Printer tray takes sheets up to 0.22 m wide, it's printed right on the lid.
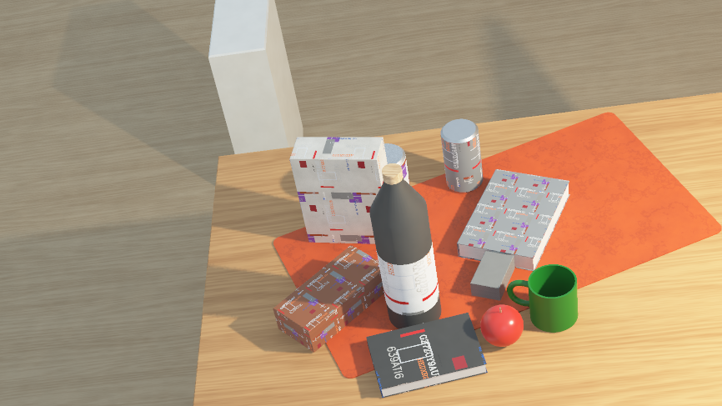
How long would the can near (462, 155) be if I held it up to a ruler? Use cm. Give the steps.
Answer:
Depth: about 224.6 cm
Edge pixels: (457, 119), (466, 192)
Size in pixels = sqrt((466 - 457)^2 + (192 - 119)^2) = 74 px
Focal length: about 1270 px
True size = depth * size in pixels / focal length = 224.6 * 74 / 1270 = 13.1 cm
